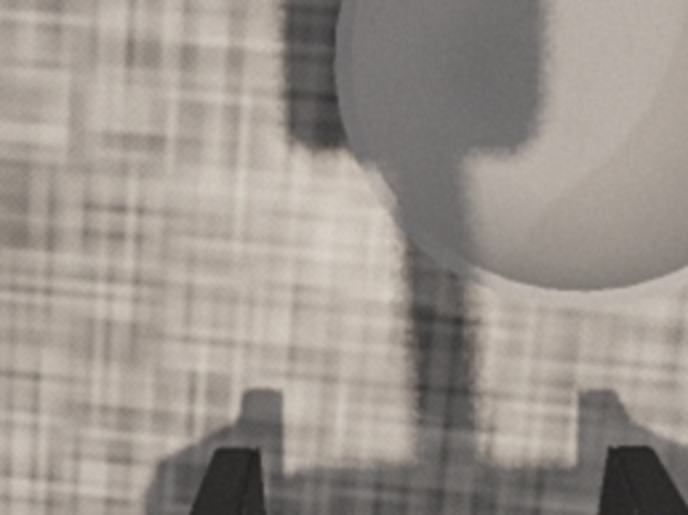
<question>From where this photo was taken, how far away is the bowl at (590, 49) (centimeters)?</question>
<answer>15.2 centimetres.</answer>
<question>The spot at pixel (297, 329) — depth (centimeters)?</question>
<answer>16.9 centimetres.</answer>
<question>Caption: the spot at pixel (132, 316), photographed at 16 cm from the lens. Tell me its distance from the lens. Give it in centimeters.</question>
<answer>16 centimetres.</answer>
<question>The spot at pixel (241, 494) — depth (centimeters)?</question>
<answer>12.3 centimetres.</answer>
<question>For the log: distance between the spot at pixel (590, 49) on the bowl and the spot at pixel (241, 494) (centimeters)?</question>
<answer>10.2 centimetres.</answer>
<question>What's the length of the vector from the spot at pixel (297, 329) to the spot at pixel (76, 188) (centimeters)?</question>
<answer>5.4 centimetres.</answer>
